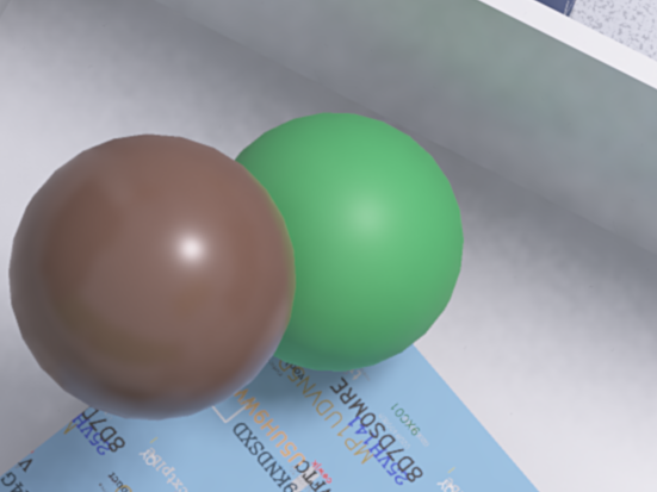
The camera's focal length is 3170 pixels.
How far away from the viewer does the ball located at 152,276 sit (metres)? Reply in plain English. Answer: The camera is separated from the ball located at 152,276 by 0.732 m.
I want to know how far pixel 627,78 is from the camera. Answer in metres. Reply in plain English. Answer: Pixel 627,78 has a depth from the camera of 0.774 m.
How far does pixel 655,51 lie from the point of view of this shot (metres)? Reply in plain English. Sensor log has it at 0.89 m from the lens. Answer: The camera sees pixel 655,51 at a depth of 0.89 m.
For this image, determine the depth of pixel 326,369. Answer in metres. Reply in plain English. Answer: Pixel 326,369 is at a depth of 0.804 m.
